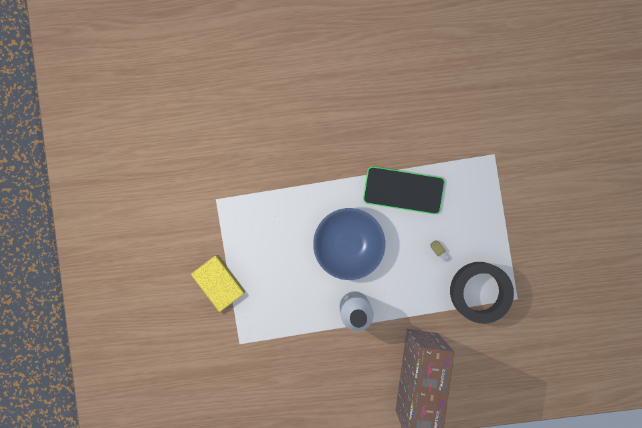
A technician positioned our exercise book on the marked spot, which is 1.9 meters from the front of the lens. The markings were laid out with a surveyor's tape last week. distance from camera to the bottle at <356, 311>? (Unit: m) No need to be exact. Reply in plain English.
I'd estimate 1.5 meters.
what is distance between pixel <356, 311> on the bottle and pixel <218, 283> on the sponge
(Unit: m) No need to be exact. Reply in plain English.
~0.3 meters
